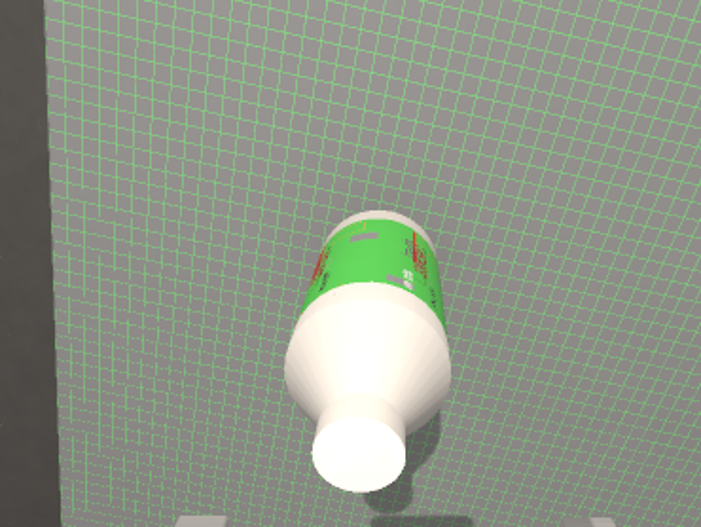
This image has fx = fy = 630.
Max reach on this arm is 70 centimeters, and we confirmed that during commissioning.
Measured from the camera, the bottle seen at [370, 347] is 21.7 centimeters away.
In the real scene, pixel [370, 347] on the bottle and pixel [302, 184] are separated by 14 centimeters, point to point.
